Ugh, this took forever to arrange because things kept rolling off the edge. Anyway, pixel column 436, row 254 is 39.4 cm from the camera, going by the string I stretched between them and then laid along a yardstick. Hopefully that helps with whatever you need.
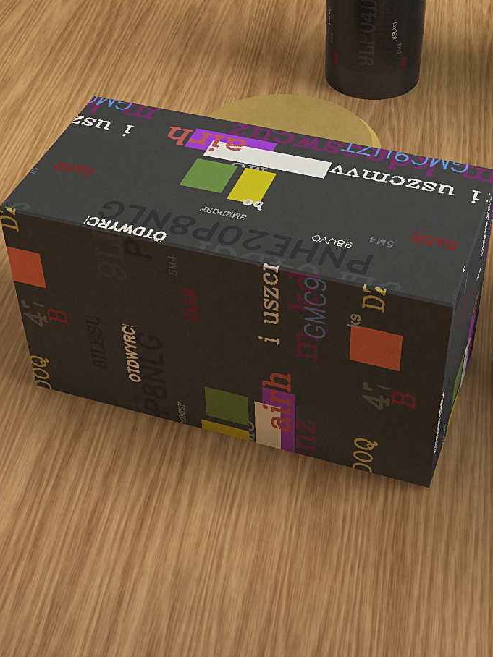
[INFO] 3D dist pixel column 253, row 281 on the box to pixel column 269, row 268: 1 cm
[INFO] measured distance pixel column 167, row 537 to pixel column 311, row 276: 11.7 cm
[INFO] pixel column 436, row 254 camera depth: 39.4 cm
